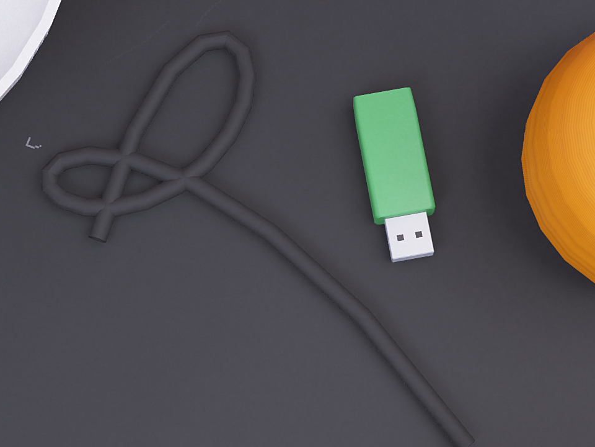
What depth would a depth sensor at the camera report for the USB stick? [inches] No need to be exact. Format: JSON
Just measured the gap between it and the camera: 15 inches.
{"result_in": 15}

